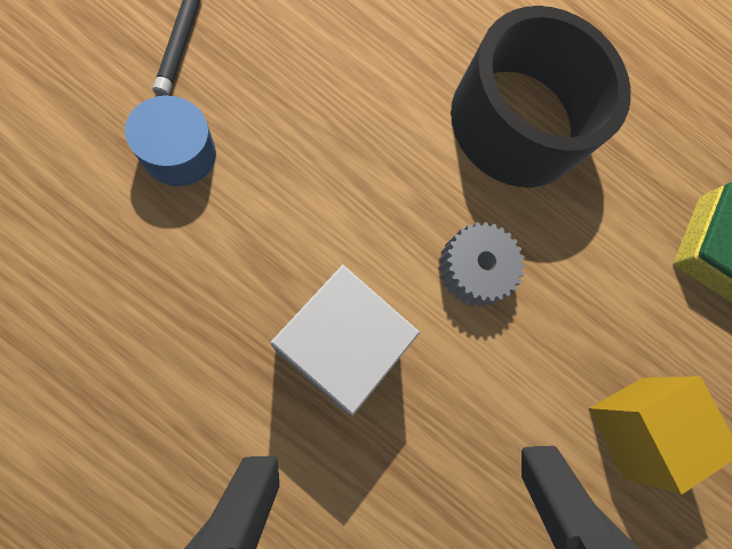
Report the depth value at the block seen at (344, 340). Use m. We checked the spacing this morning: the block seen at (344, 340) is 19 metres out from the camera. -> That 19 metres doesn't fit this picture. I'd estimate 0.204 metres.
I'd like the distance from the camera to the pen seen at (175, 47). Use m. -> 0.268 metres
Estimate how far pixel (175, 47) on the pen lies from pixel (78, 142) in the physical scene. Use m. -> 0.075 metres
